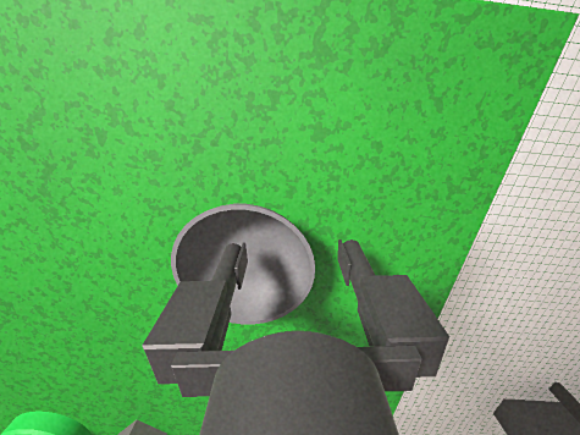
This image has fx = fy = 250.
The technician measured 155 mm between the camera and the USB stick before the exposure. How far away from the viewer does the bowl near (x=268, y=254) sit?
191 mm, roughly.

